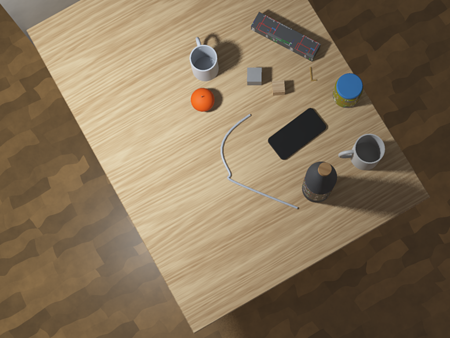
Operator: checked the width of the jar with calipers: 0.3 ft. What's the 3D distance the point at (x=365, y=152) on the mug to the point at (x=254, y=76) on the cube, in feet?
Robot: 1.5 ft
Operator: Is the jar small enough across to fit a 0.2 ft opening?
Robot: no
